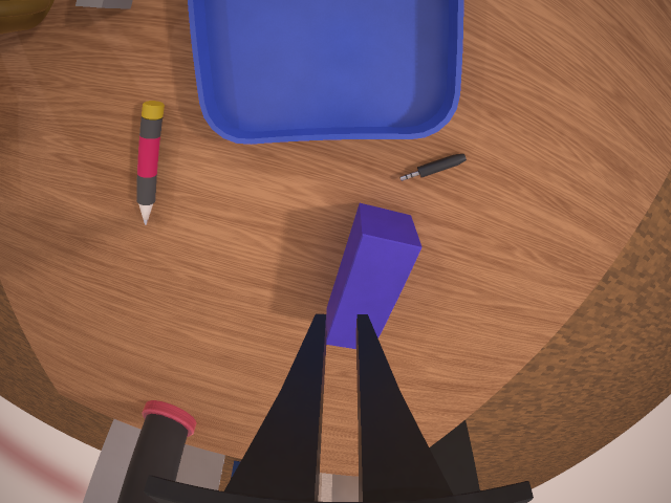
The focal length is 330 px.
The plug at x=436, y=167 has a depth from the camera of 8 in.
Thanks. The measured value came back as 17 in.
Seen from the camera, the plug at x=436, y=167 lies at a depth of 17 in.
